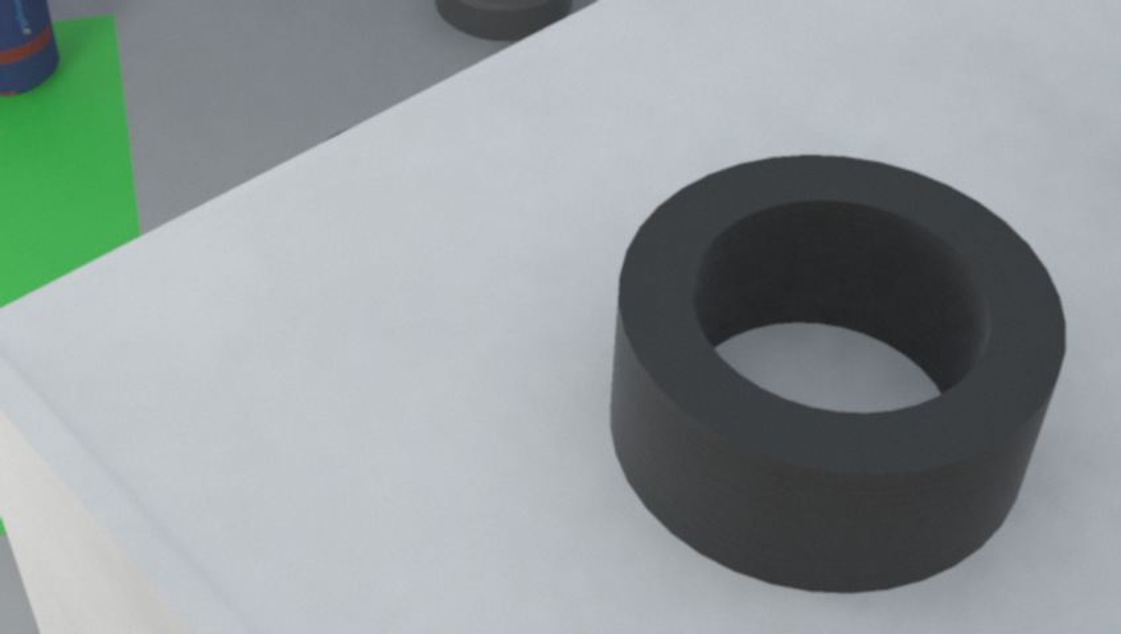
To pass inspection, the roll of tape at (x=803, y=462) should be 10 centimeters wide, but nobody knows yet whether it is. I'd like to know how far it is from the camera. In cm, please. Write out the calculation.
Actual size ≈ 10.8 cm
Opposite edges: (614, 358), (1053, 390)
Size in pixels = √((1053 − 614)² + (390 − 358)²) = 440 px
Focal length ≈ 1750 px
Distance = focal length × actual size / size in pixels = 1750 × 10.8 / 440 = 43.0 cm
